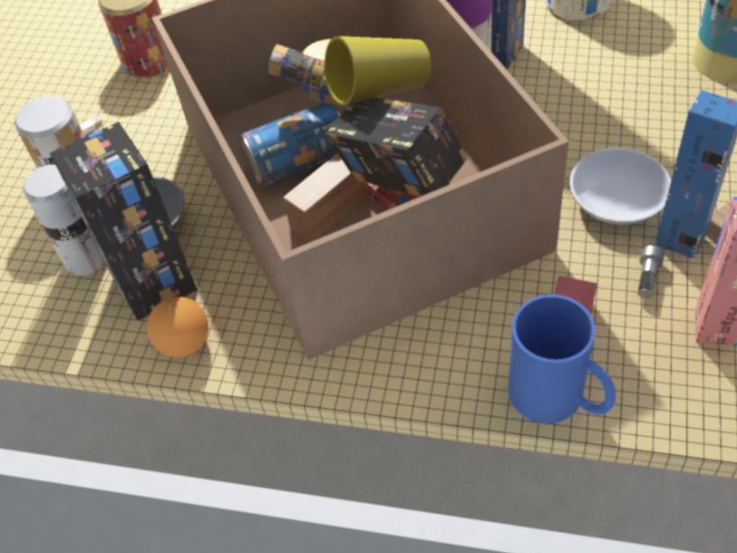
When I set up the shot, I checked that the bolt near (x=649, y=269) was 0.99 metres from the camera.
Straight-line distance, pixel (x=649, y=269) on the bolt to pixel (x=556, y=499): 0.821 metres.
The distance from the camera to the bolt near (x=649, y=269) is 0.99 metres.
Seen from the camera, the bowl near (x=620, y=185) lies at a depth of 1.085 metres.
